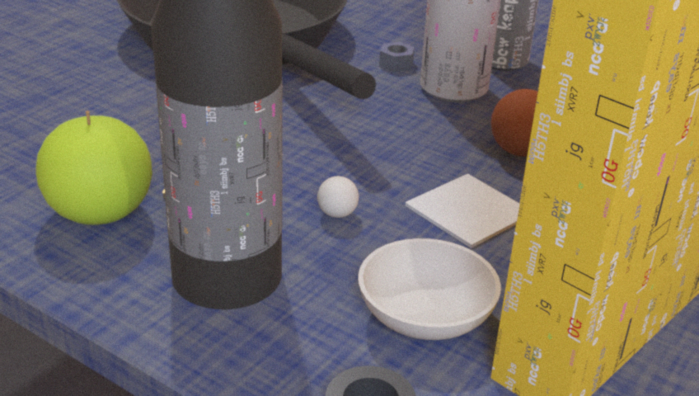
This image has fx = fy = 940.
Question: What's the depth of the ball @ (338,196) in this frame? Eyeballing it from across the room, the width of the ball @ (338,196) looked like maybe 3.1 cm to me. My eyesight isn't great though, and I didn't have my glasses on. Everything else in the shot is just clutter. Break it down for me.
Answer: Physical span ≈ 3.0 cm
Opposite edges: (317, 197), (358, 197)
Span in the image = 358 - 317 = 41 px
Distance = focal length * physical span / span in the image = 940 * 3.0 / 41 = 68.8 cm
